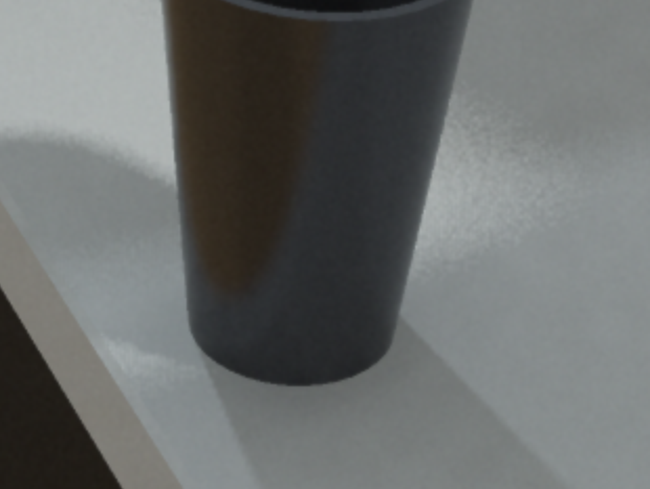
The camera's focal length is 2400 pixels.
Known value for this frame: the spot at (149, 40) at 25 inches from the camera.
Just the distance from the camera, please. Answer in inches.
25 inches
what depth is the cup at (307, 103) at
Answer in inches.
18.5 inches
